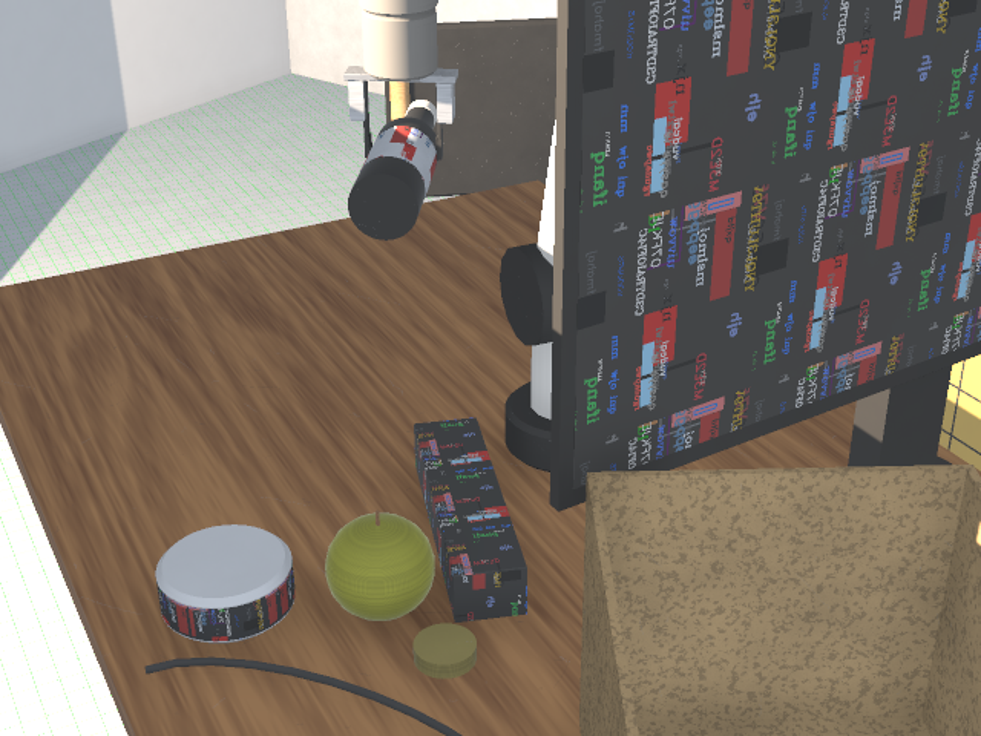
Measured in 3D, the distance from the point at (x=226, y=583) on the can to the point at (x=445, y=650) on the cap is 14.2 cm.
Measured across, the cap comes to 3.7 cm.
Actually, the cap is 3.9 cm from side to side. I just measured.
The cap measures 3.9 cm across.
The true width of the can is 8.7 cm.
